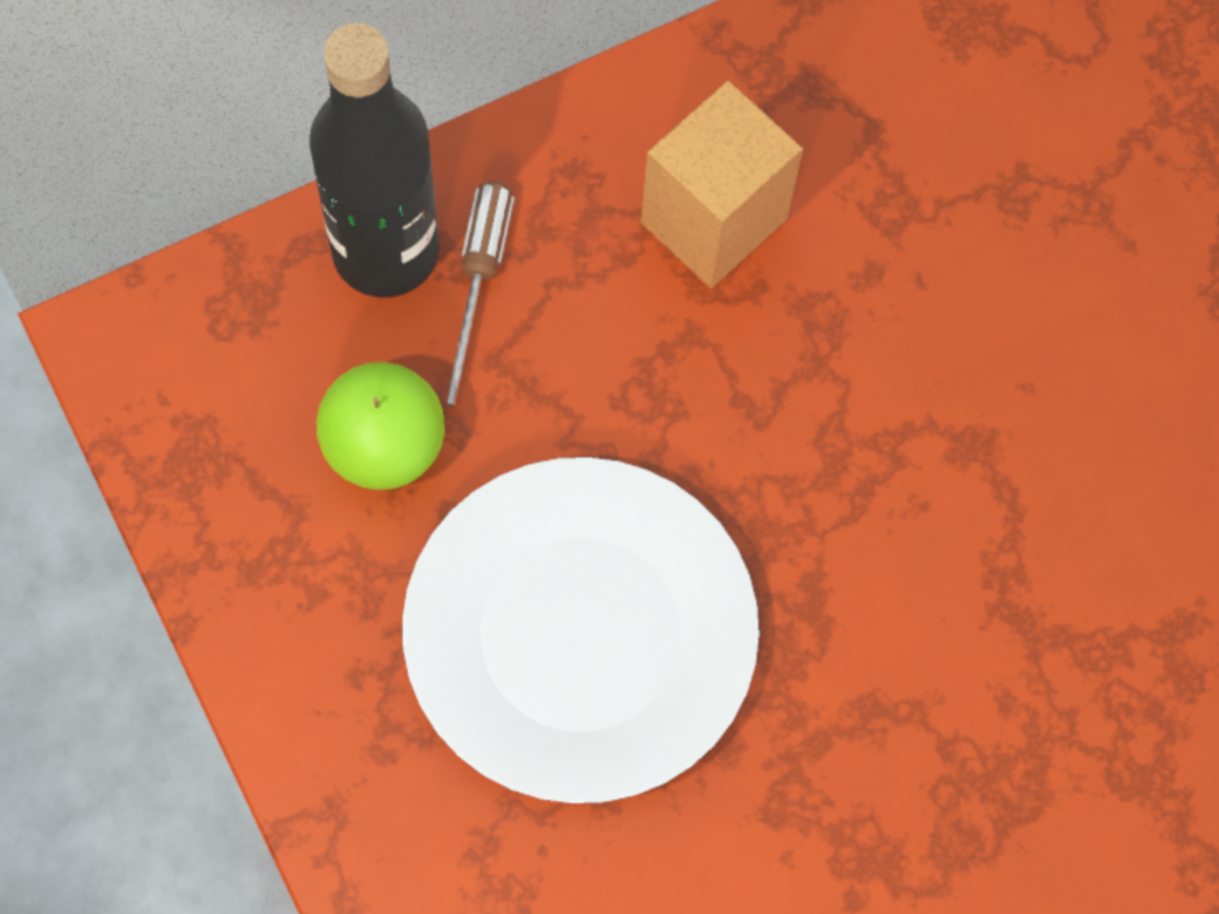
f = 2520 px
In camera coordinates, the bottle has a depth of 4.1 feet.
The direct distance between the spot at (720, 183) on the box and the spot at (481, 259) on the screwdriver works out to 0.5 feet.
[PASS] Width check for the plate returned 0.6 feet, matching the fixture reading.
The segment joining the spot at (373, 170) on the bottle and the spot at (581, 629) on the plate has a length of 0.9 feet.
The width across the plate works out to 0.6 feet.
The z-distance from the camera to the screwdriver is 4.5 feet.
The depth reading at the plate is 4.3 feet.
